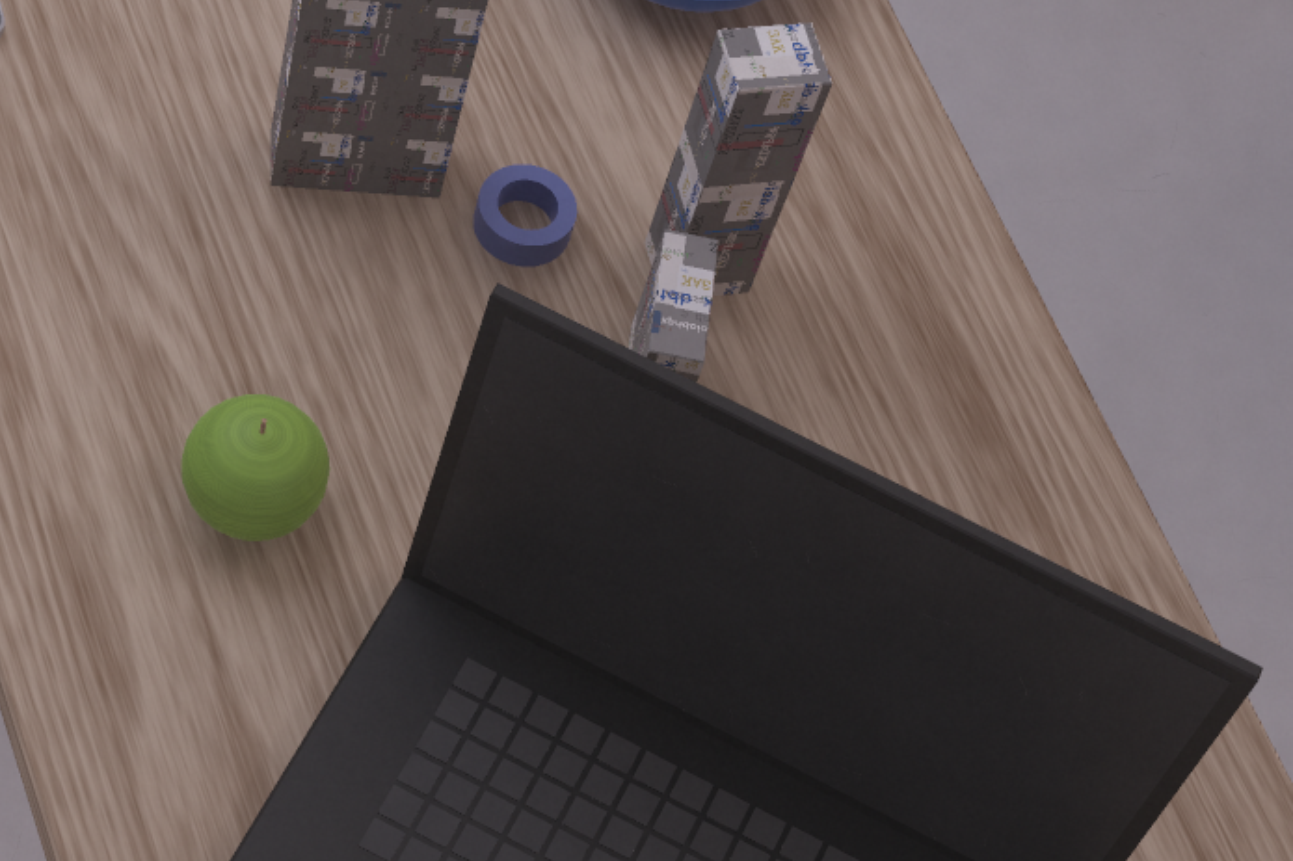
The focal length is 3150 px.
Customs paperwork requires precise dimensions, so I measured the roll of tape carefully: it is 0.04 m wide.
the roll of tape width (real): 0.04 m
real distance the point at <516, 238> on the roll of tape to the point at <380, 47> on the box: 0.11 m
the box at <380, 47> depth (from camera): 1.21 m
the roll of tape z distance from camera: 1.27 m
